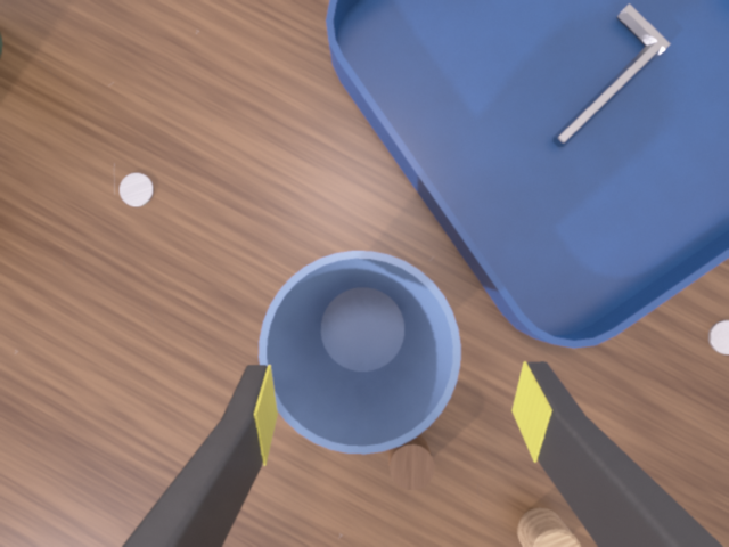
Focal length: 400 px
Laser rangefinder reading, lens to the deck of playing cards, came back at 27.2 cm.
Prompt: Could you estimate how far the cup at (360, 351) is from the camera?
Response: 23.6 cm.

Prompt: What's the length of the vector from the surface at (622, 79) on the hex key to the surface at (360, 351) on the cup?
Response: 21.9 cm.

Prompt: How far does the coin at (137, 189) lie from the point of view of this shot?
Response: 24.2 cm.

